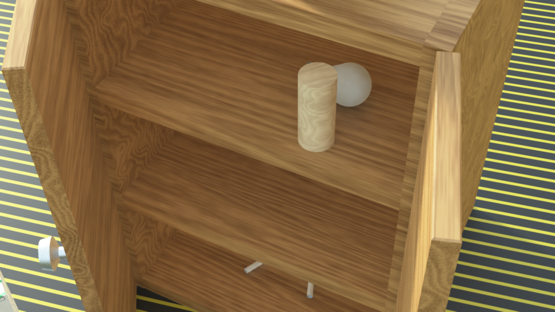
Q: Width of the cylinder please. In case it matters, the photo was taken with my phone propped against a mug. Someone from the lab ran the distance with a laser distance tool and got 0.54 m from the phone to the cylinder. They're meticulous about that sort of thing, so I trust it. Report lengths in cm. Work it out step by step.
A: Distance = 54.0 cm (your figure)
Edges: (298, 106), (336, 107)
Size in pixels = √((336 − 298)² + (107 − 106)²) = 38 px
Focal length ≈ 800 px
True size = distance × size in pixels / focal length = 54.0 × 38 / 800 = 2.6 cm
